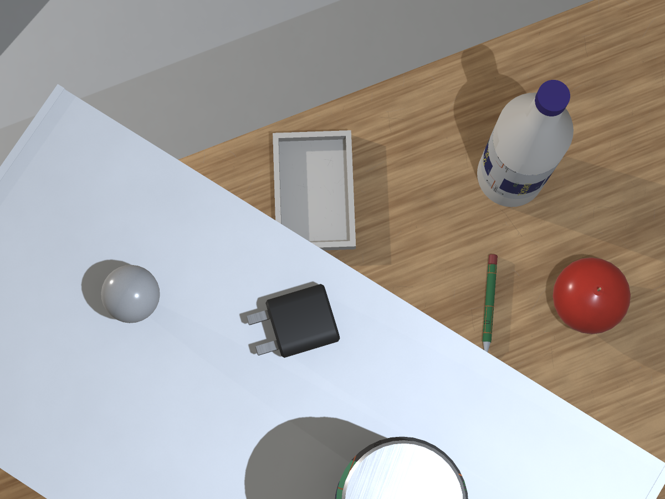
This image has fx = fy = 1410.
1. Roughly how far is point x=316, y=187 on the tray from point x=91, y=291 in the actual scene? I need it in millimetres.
About 618 millimeters.
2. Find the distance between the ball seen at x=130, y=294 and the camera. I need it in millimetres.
About 950 millimeters.
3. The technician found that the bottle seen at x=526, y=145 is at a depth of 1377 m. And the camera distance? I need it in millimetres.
1377 m can't be right. It looks like about 1377 millimeters.
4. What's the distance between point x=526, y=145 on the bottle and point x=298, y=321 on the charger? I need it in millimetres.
About 484 millimeters.
